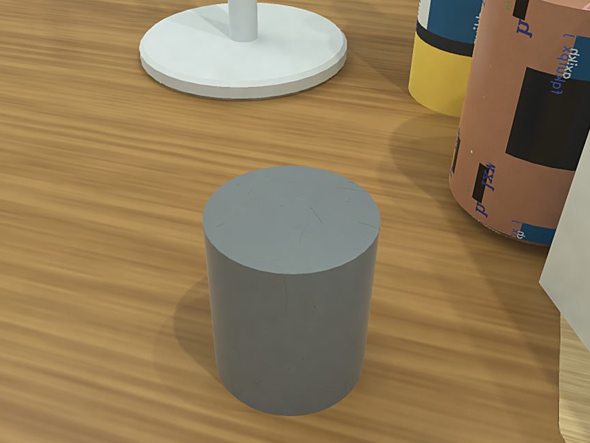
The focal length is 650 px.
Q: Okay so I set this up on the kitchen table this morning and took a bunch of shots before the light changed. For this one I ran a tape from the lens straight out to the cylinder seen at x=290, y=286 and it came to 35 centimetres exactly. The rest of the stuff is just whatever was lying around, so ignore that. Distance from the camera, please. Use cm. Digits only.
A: 35
